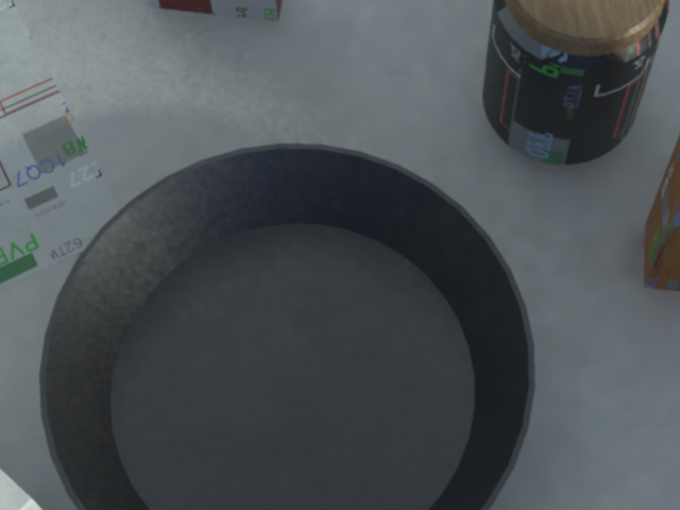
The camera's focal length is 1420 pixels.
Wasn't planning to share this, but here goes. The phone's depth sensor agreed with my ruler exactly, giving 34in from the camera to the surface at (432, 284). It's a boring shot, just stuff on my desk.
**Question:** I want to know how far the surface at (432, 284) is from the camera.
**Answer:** 34in

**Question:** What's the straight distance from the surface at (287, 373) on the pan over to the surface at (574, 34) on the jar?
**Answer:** Approximately 10.2in

